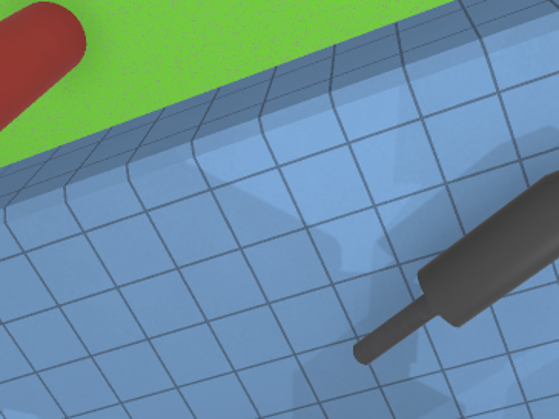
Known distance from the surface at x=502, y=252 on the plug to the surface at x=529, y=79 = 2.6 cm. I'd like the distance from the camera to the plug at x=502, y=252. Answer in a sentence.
That's 10.6 cm.
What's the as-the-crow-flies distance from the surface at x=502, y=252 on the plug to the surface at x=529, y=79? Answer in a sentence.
It comes to 2.6 cm.
